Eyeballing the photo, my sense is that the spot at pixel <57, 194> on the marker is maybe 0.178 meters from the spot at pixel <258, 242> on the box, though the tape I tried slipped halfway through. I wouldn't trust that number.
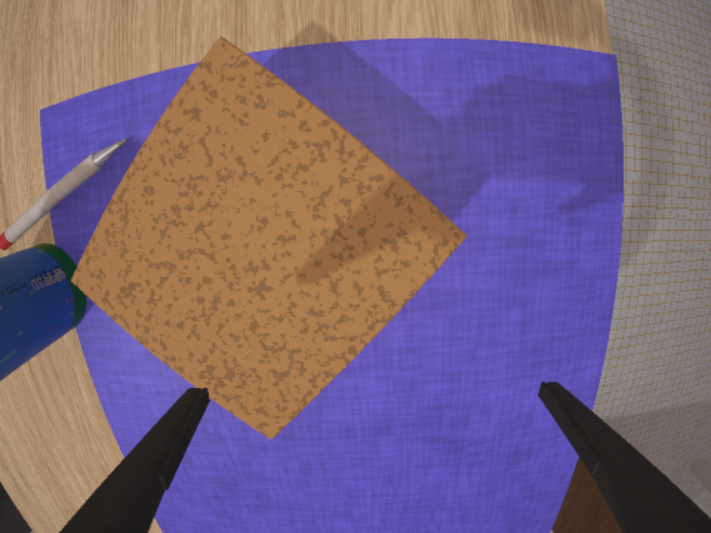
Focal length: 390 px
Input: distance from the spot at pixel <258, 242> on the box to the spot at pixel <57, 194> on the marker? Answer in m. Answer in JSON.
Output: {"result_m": 0.161}
